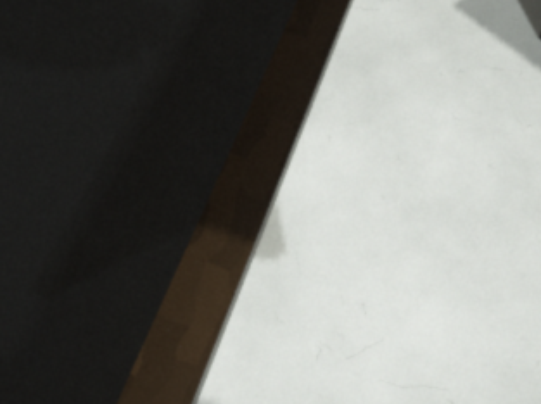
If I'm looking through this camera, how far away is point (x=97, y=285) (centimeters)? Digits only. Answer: 72.7
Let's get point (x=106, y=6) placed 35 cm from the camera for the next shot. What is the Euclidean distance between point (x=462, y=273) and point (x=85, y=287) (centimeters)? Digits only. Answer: 58
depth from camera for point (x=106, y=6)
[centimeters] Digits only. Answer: 55
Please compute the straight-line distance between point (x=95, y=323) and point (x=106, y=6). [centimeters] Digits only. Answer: 41.8
